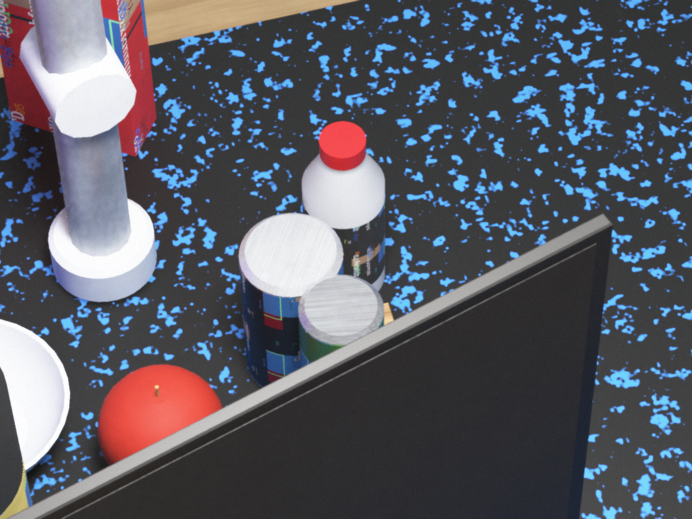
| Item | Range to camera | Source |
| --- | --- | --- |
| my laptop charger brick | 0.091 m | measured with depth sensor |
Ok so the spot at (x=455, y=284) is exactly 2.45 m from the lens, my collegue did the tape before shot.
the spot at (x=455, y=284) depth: 2.45 m
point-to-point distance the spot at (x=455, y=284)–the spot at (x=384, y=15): 0.34 m
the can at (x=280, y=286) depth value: 2.24 m
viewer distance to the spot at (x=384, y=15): 2.65 m
